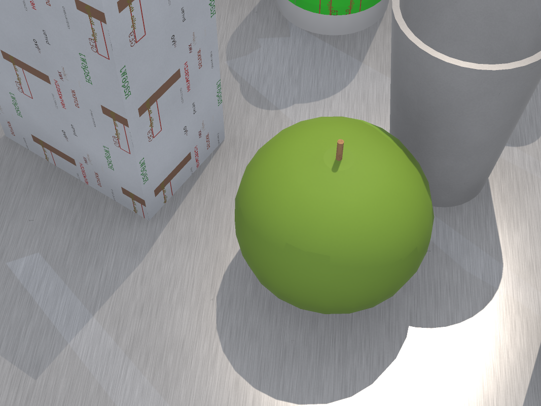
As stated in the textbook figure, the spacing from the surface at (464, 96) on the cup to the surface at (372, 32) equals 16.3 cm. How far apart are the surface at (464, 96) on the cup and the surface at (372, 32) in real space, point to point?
16.3 cm
